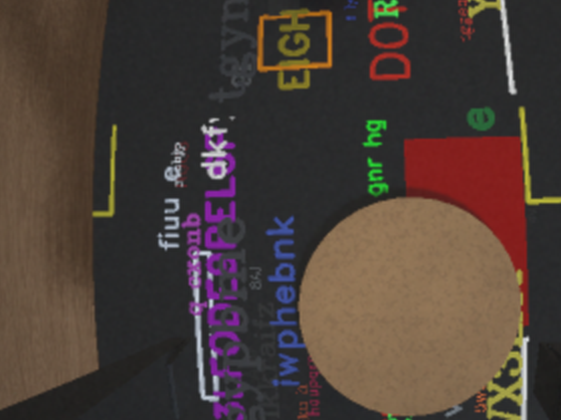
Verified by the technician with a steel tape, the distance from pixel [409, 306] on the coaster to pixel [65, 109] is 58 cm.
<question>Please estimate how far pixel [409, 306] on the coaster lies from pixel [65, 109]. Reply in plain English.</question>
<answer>Taking depth into account, pixel [409, 306] on the coaster and pixel [65, 109] are 58 cm apart.</answer>
